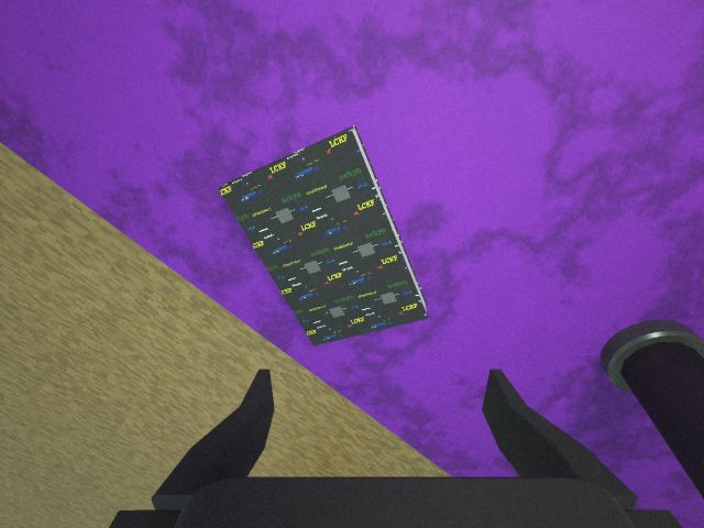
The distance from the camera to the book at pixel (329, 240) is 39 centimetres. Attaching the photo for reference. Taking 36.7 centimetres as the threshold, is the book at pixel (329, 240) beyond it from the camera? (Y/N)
Y

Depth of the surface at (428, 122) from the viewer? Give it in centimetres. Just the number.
34.1

